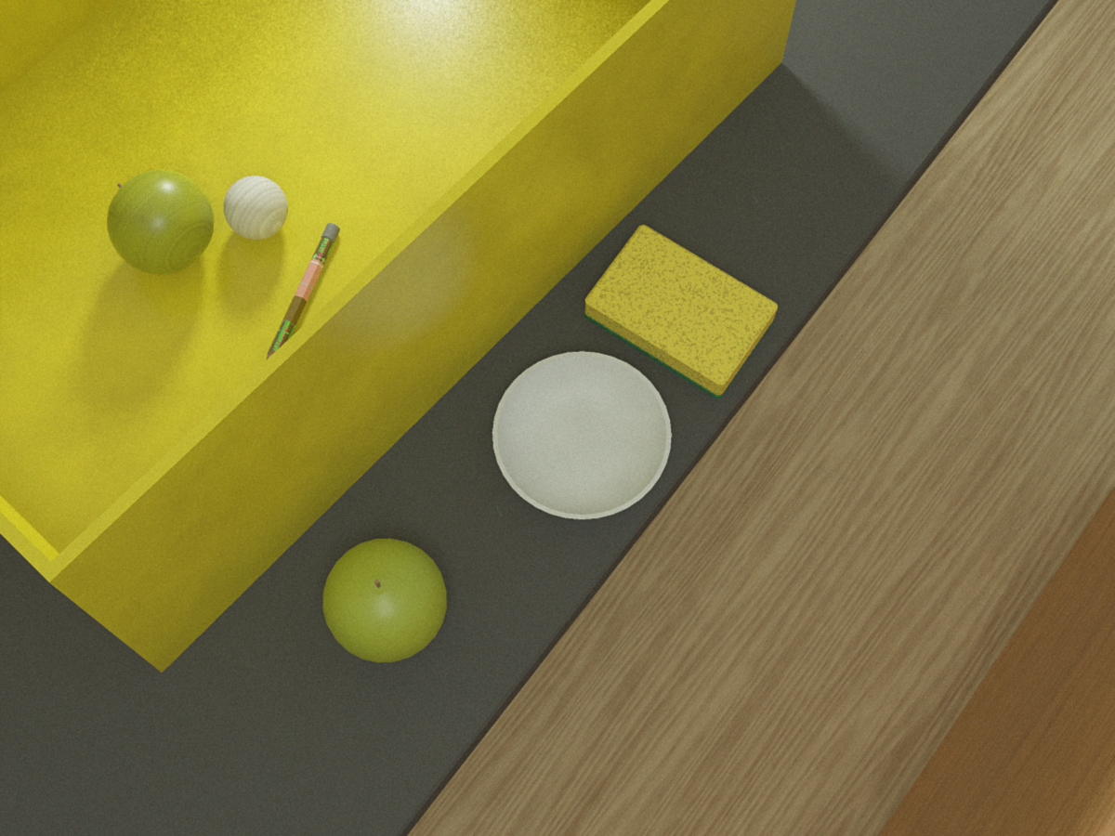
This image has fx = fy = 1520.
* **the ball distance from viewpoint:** 40 inches.
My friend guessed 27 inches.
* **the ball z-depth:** 40 inches.
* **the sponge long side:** 4 inches.
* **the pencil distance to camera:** 40 inches.
